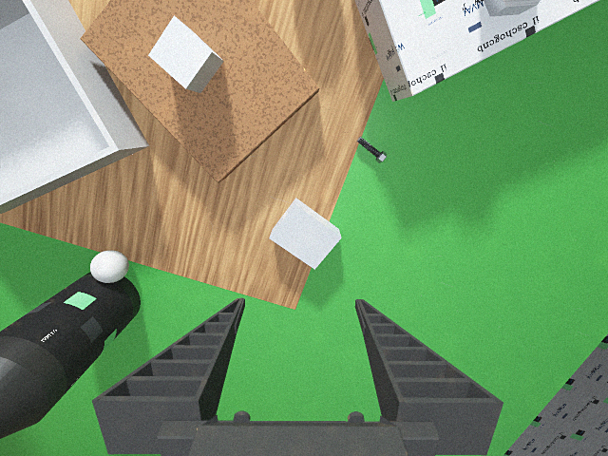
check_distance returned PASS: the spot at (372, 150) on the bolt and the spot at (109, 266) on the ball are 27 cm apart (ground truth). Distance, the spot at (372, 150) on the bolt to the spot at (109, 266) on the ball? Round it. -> 27 cm
